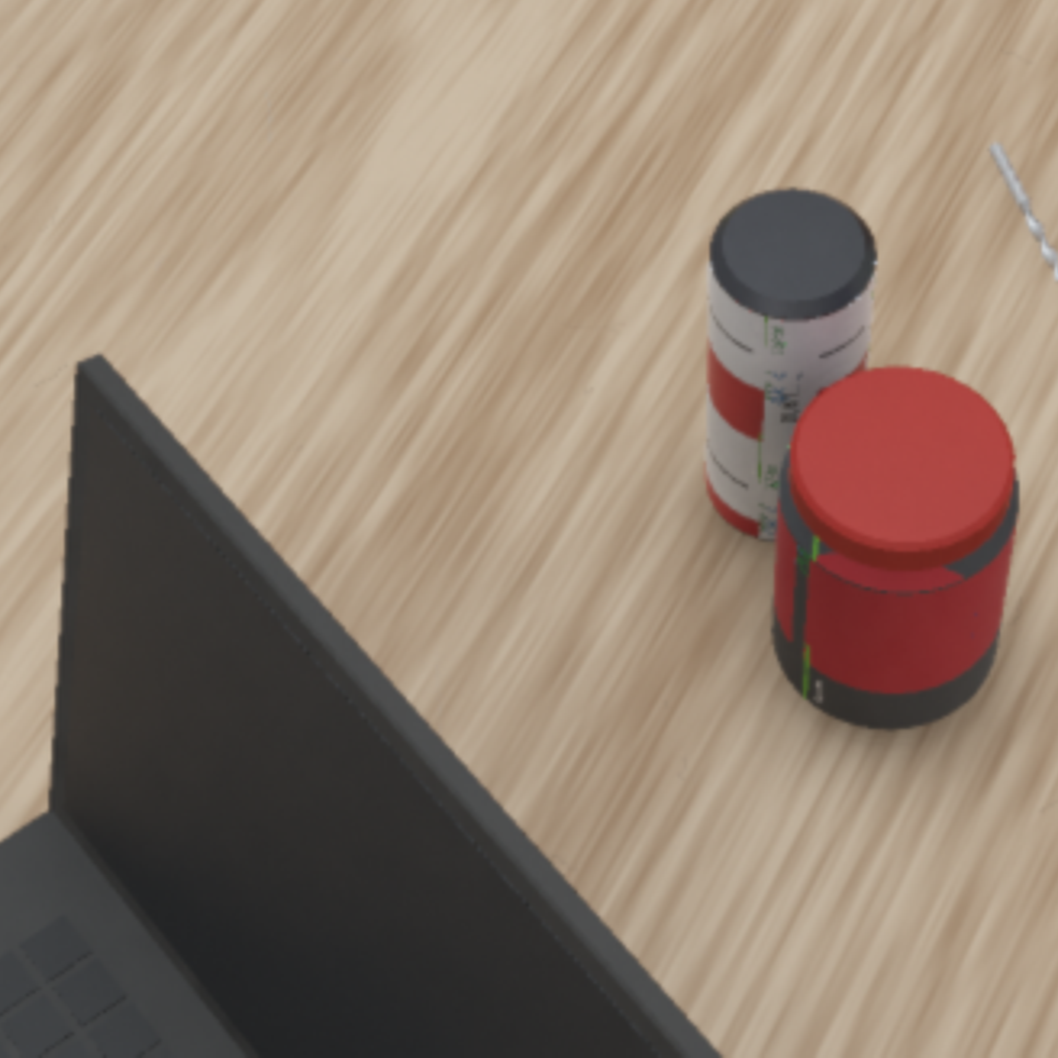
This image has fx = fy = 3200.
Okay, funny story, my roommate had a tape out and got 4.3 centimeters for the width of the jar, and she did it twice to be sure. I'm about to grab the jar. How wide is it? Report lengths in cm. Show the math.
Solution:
Physical size = 4.3 cm (your figure)
No estimate is needed, so the answer is 4.3 cm.
